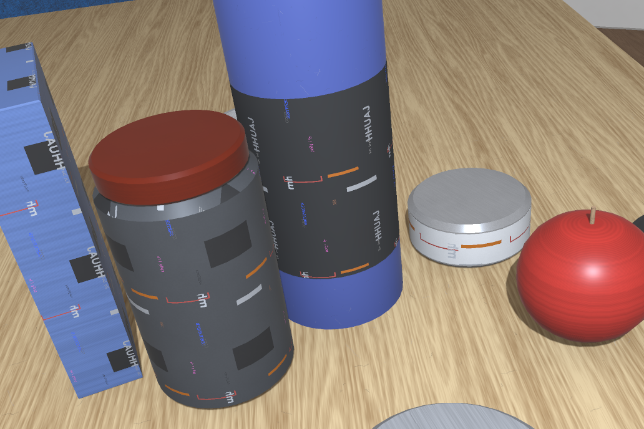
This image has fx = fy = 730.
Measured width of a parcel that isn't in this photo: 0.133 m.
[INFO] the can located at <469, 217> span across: 0.081 m
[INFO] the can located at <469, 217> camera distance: 0.481 m
